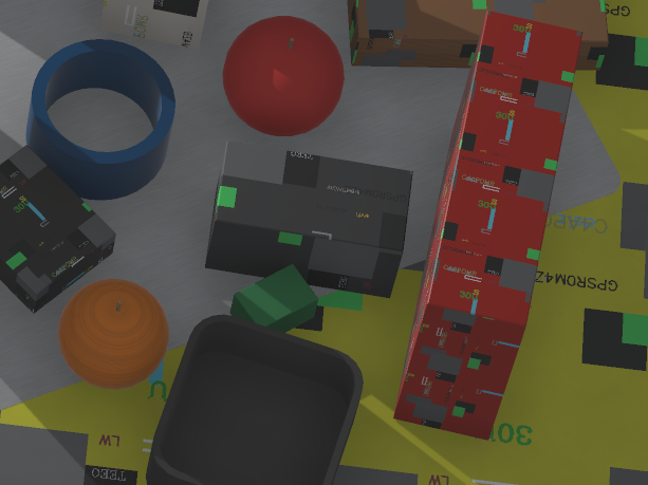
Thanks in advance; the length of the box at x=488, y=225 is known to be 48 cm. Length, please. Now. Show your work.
Physical span: about 48.0 cm (as stated)
No estimate is needed, so the answer is 48.0 cm.
